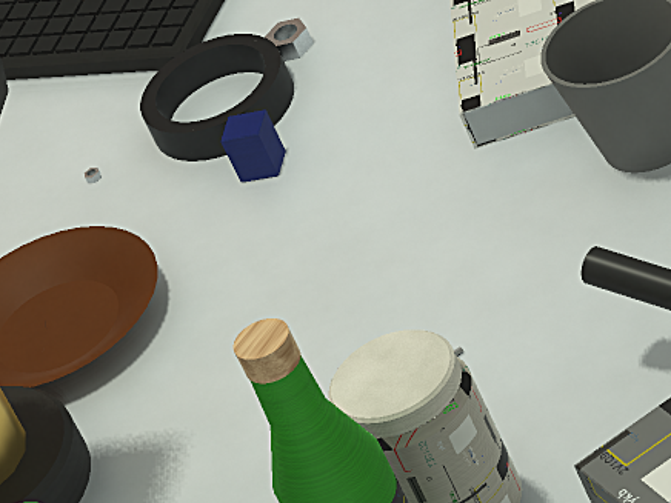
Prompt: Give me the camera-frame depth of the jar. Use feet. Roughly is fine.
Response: 7 ft.

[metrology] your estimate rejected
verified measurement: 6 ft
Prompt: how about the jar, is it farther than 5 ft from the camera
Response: Yes.

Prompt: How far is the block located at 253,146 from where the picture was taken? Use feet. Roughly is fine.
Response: 7 ft.

